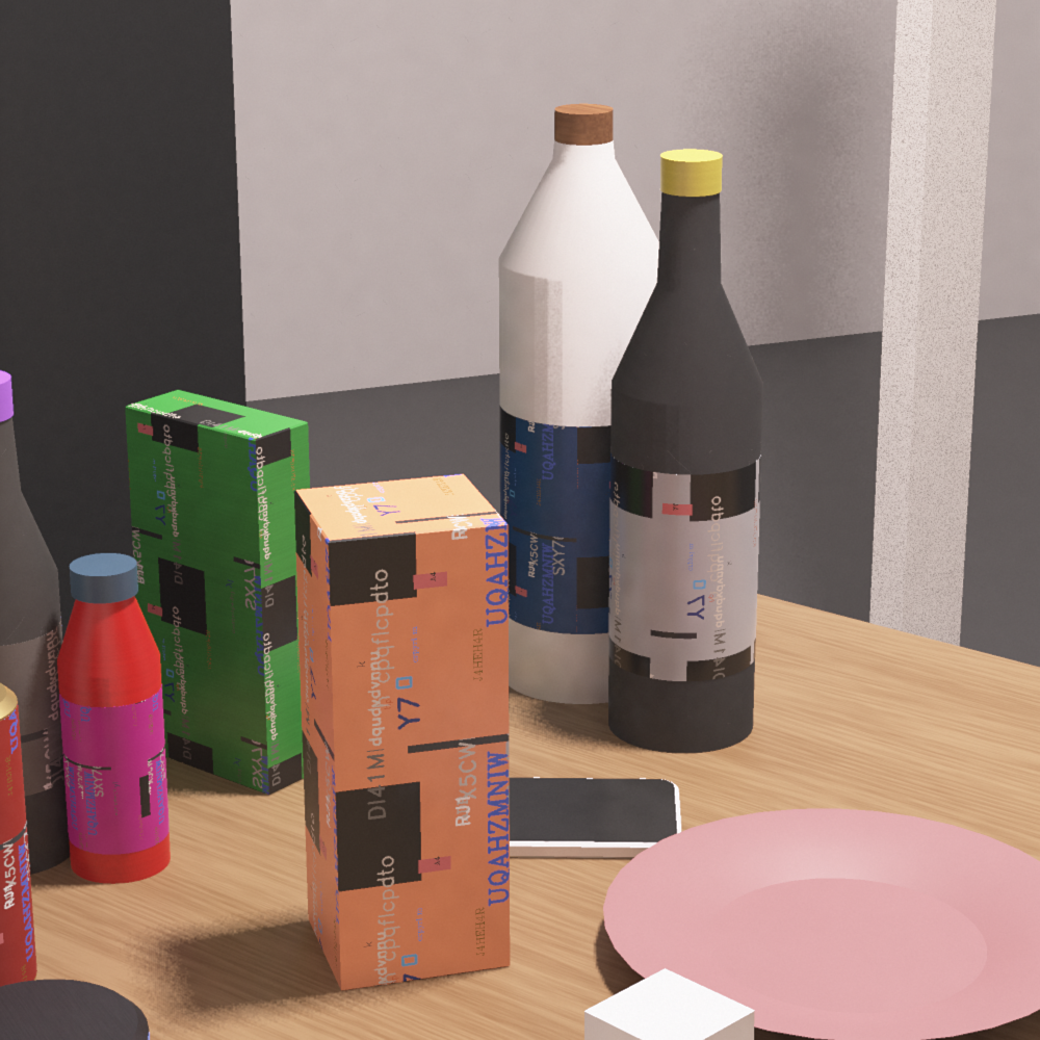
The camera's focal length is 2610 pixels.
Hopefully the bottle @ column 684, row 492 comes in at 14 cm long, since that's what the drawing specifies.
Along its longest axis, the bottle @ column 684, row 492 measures 31 cm.
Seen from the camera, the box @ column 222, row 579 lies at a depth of 127 cm.
